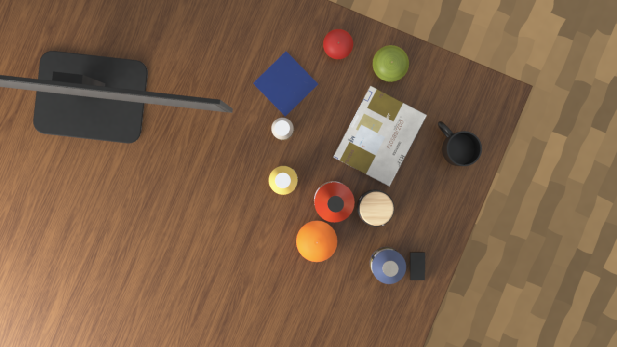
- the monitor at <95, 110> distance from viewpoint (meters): 2.7
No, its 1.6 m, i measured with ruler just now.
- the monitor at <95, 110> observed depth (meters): 1.6
